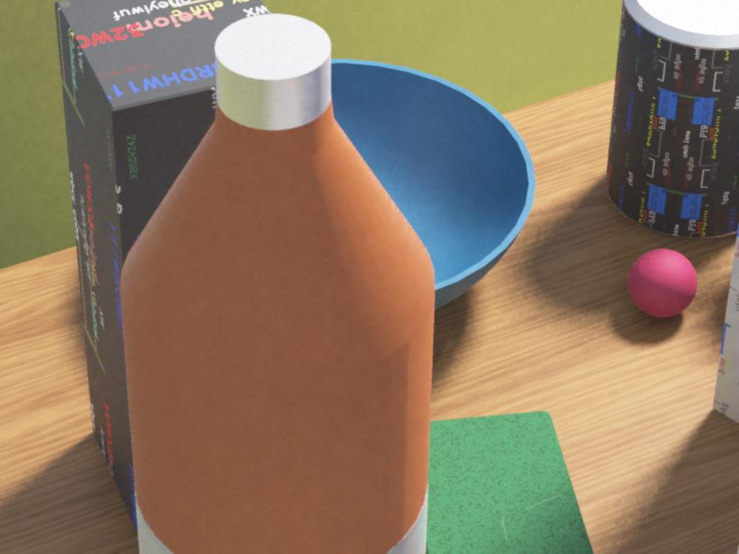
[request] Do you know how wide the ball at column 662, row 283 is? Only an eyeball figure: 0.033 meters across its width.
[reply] 0.028 meters
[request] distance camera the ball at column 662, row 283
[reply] 0.949 meters
